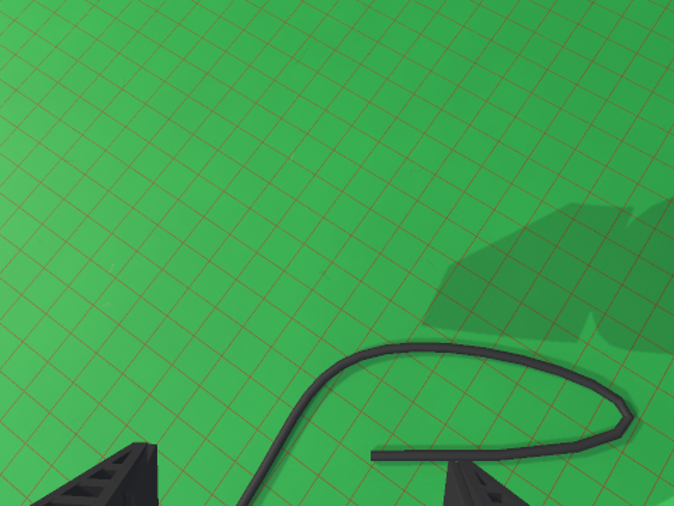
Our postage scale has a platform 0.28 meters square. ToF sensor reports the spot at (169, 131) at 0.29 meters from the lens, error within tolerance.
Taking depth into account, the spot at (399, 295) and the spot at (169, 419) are 0.111 meters apart.
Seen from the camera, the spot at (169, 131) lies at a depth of 0.29 meters.
